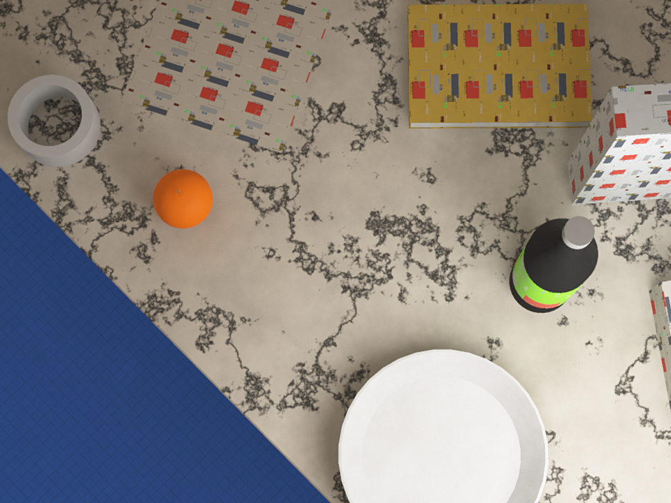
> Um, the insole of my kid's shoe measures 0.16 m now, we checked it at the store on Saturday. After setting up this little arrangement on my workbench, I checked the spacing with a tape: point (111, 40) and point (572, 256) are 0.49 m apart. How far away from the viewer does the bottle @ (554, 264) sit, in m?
1.04 m.
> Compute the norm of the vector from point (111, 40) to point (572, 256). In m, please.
0.49 m.
